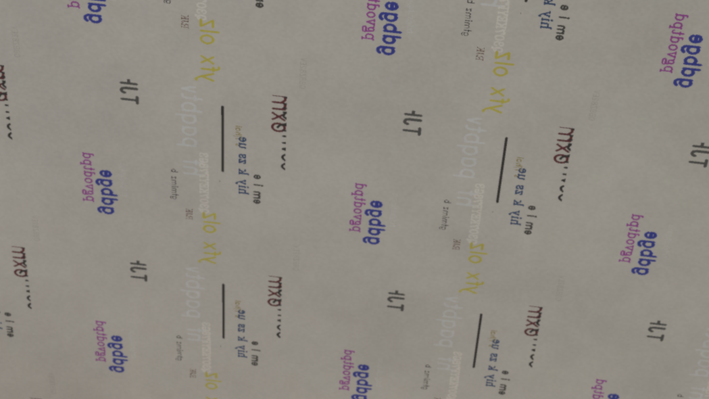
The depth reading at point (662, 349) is 470 mm.
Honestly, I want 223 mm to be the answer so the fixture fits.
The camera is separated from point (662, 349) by 470 mm.
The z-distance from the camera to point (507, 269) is 456 mm.
